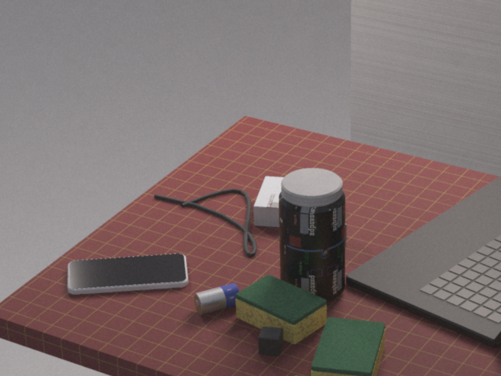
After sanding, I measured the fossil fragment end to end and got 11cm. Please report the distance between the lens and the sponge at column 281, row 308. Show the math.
Actual size ≈ 10.2 cm
Opposite edges: (240, 291), (320, 326)
Apparent size = √((320 - 240)² + (326 - 291)²) = 87 px
Focal length ≈ 1670 px
Distance from the camera = focal length × actual size / apparent size = 1670 × 10.2 / 87 = 195.8 cm
